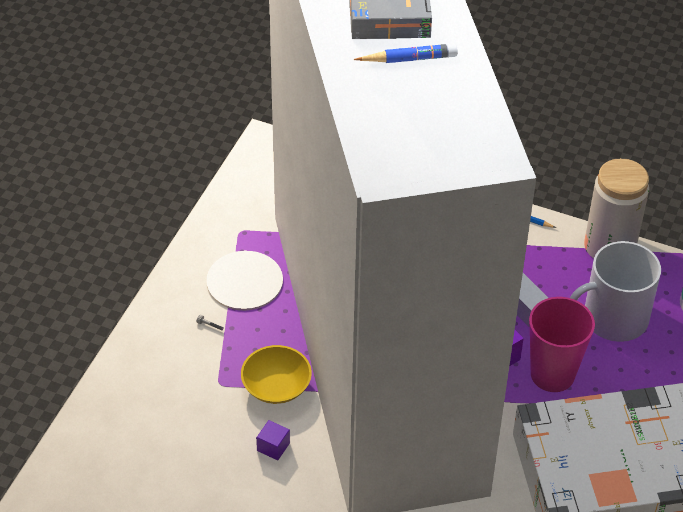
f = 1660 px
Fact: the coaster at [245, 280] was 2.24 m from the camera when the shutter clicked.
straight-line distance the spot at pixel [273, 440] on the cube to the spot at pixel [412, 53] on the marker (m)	0.57
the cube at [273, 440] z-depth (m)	2.04
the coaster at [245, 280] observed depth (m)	2.24
